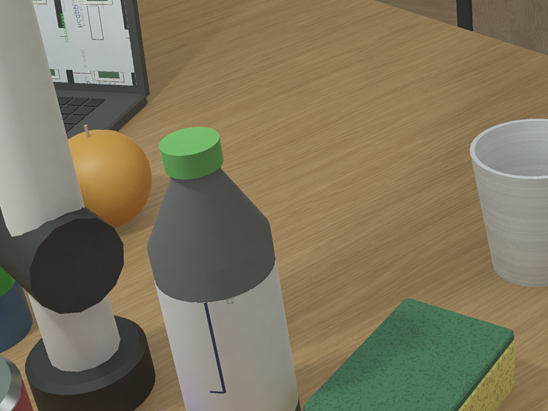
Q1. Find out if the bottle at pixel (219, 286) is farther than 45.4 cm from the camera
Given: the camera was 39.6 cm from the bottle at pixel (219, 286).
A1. No

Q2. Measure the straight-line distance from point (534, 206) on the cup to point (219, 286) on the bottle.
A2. Roughly 17.9 cm

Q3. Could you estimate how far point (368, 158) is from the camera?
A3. Roughly 66.8 cm

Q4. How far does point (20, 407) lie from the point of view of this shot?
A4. Roughly 37.1 cm

